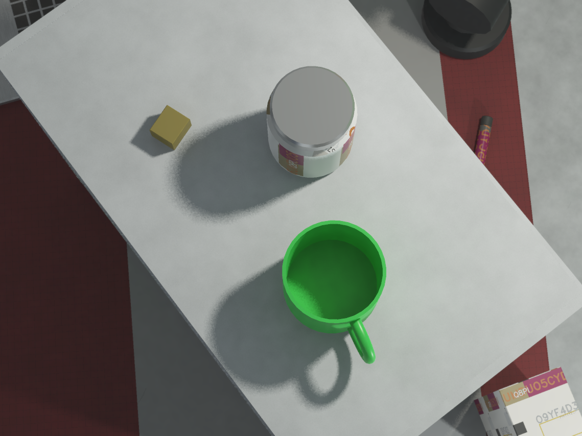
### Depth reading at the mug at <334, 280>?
109.6 cm

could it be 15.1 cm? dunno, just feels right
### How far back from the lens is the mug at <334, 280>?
109.6 cm

